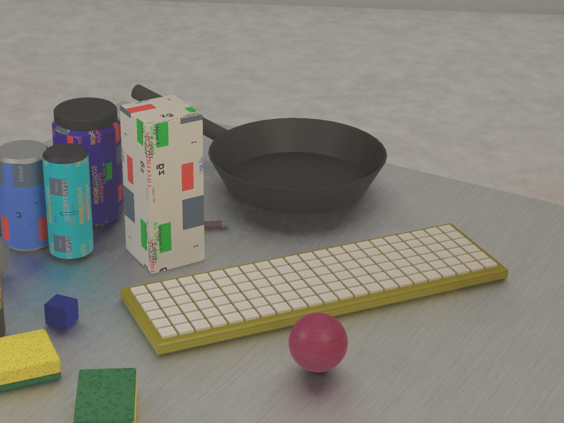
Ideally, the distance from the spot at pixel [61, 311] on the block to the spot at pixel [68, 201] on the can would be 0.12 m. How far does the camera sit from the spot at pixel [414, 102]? ~3.74 m
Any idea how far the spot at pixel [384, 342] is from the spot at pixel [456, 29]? ~3.09 m
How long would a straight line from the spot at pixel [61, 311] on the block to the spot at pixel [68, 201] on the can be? ~0.16 m
